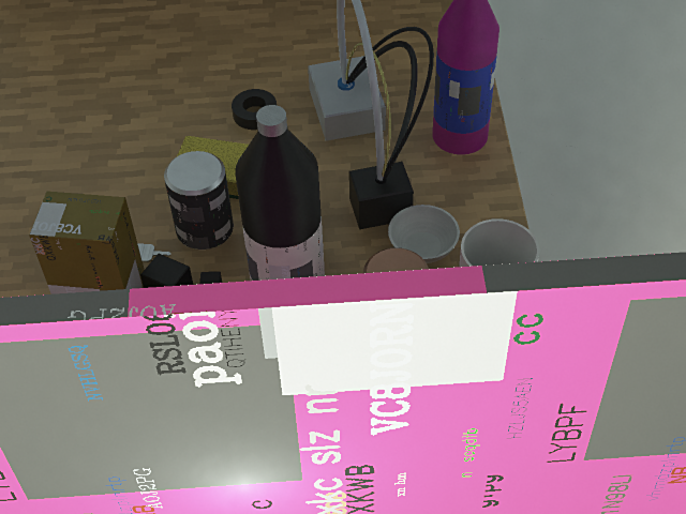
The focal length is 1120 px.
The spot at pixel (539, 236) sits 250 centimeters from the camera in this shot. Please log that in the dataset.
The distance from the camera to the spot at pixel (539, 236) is 250 centimeters.
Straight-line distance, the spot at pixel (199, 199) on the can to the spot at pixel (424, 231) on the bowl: 29 centimeters.
